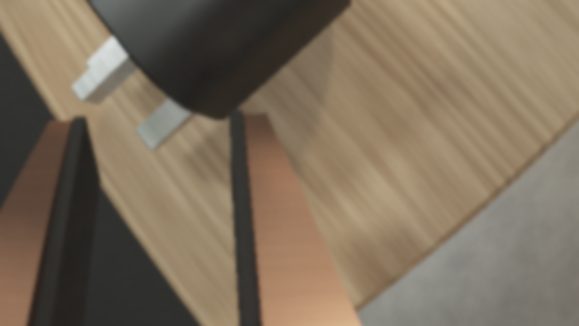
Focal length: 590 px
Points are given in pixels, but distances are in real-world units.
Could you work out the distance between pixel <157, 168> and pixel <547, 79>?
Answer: 9.9 centimetres
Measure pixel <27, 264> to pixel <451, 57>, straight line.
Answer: 10.4 centimetres
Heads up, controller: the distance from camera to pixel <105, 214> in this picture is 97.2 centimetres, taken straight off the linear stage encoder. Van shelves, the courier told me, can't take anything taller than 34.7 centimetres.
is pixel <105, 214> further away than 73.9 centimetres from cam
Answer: Yes
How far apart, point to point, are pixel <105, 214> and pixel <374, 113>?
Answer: 90.1 centimetres
